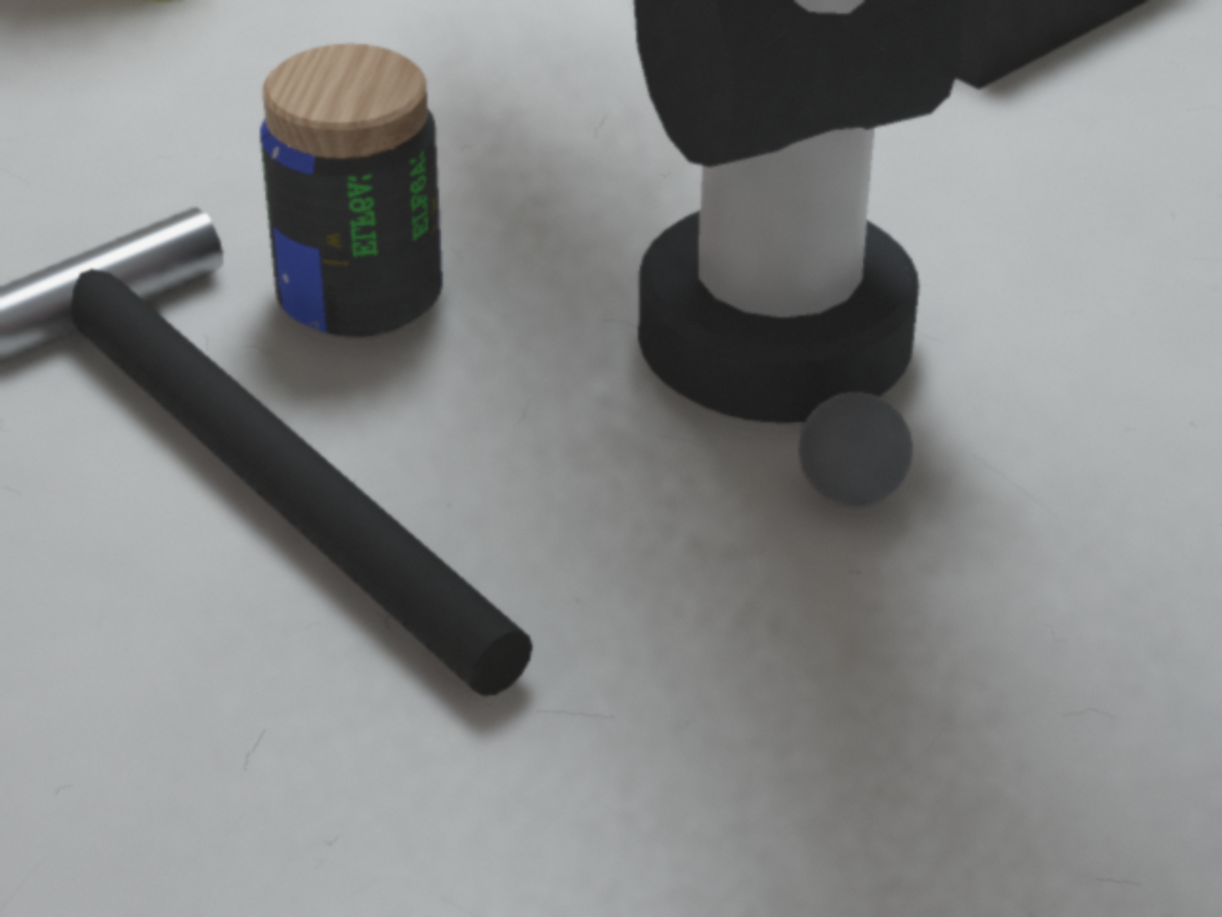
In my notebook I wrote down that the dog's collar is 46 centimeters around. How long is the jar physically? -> About 10.9 centimeters
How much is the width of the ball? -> About 3.9 centimeters
